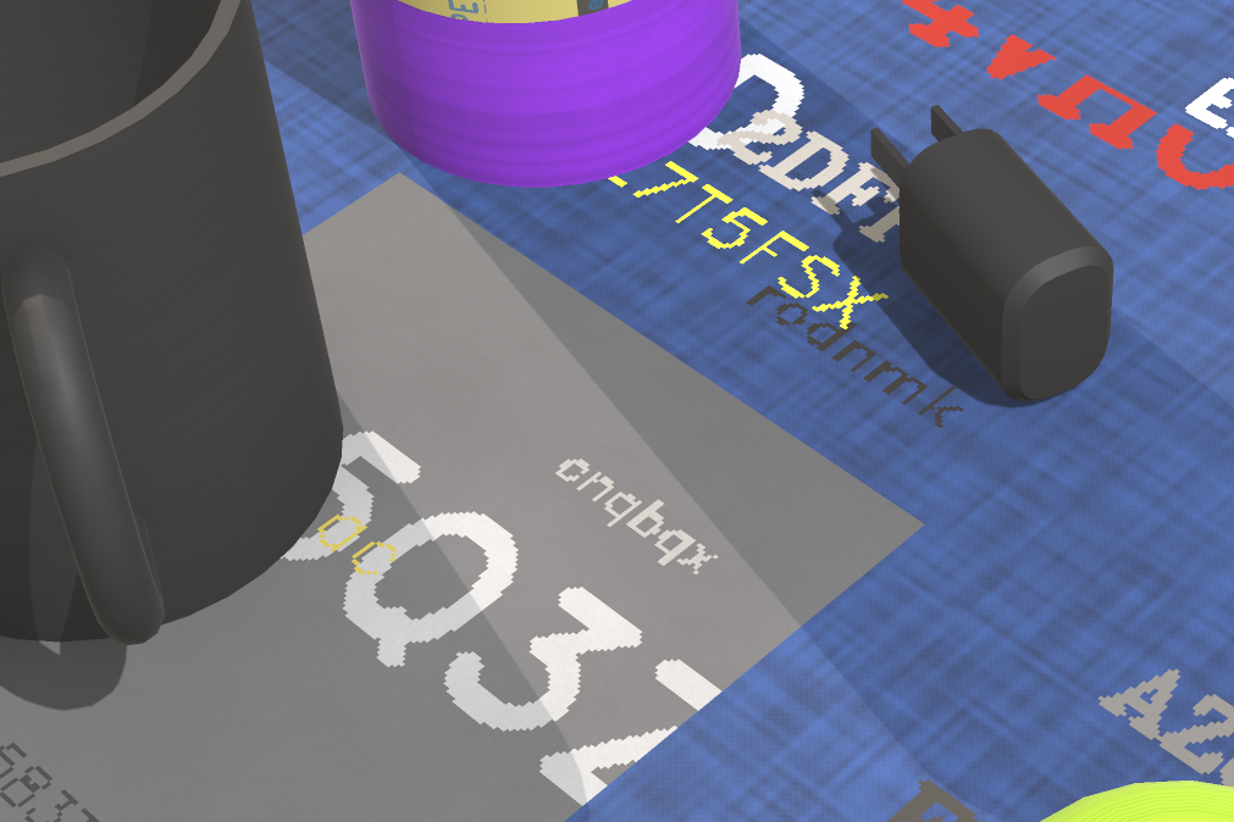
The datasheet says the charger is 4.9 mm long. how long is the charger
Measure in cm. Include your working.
4.9 mm can't be right, so I'll go by the picture.
Distance ≈ 50.7 cm
Opposite edges: (917, 156), (1094, 368)
Span in pixels = √((1094 - 917)² + (368 - 156)²) = 276 px
Focal length ≈ 2880 px
Real span = distance · span in pixels / focal length = 50.7 · 276 / 2880 = 4.9 cm
